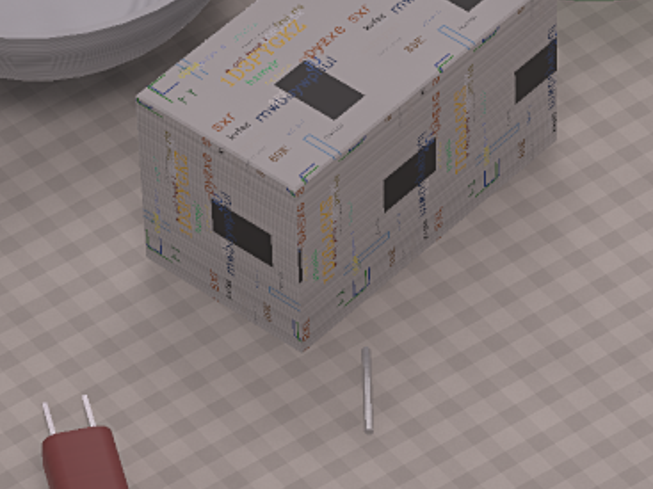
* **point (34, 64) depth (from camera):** 1.92 m.
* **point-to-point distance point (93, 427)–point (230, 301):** 0.08 m.
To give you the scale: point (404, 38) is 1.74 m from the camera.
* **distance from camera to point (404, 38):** 1.74 m.
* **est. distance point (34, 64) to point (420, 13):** 0.12 m.
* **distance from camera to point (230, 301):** 1.76 m.
